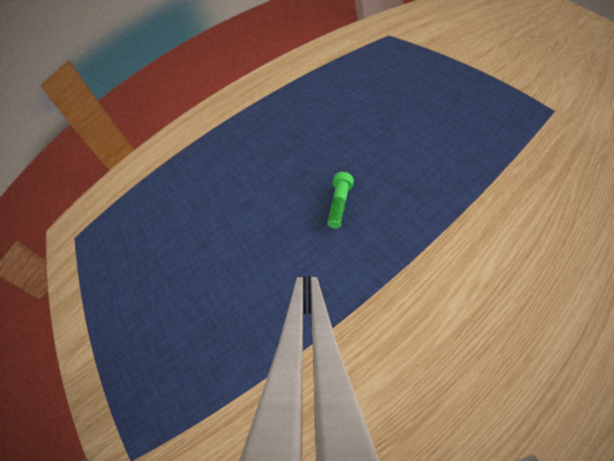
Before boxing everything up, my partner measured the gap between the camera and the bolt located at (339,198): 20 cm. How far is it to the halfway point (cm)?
10 cm.

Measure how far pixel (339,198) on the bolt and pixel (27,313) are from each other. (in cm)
About 191.3 cm.

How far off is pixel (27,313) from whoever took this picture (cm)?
About 115.5 cm.

